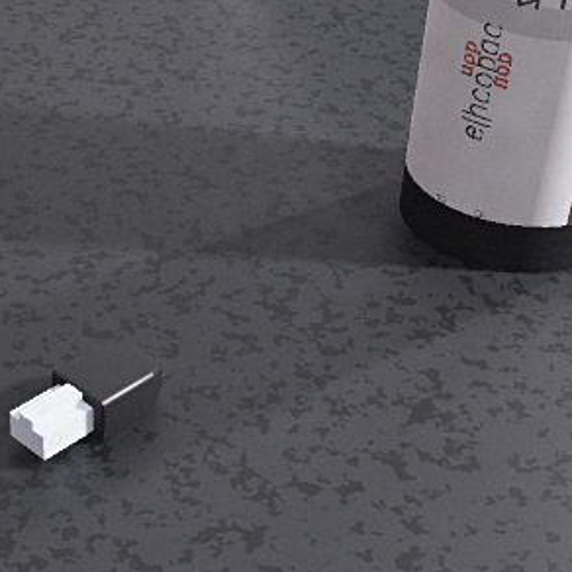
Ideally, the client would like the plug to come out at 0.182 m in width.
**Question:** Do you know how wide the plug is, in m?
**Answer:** 0.019

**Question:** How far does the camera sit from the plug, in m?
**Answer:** 0.32

